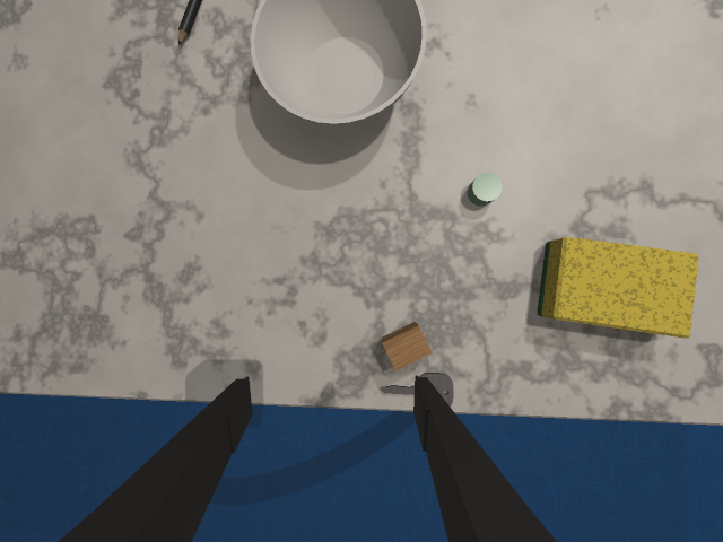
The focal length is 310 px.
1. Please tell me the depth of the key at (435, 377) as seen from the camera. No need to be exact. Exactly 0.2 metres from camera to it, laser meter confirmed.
The range from the camera to the key at (435, 377) is 0.2 metres.
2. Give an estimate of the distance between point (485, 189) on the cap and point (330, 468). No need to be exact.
The 3D distance between point (485, 189) on the cap and point (330, 468) comes to 1.01 metres.
